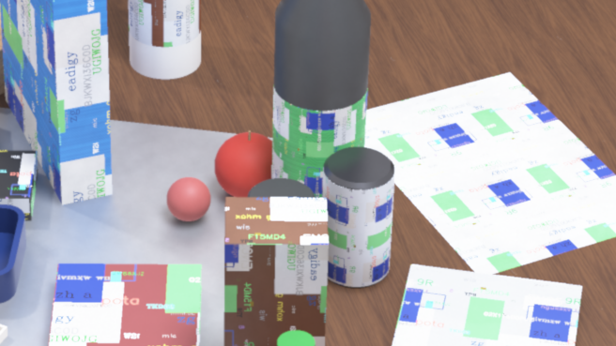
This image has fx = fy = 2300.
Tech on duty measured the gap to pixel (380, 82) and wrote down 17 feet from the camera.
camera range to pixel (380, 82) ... 17 feet.
